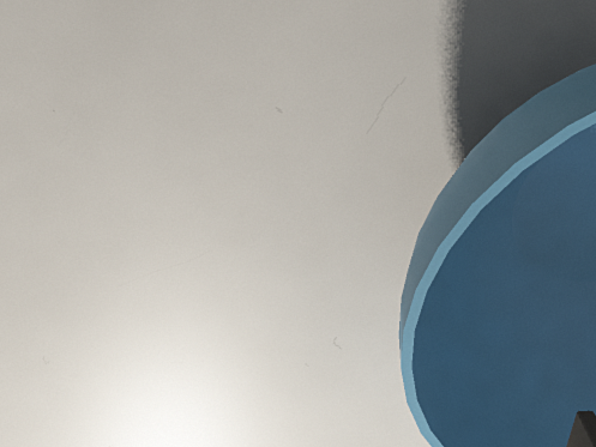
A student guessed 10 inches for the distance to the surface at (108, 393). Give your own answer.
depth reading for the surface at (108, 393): 12.9 inches
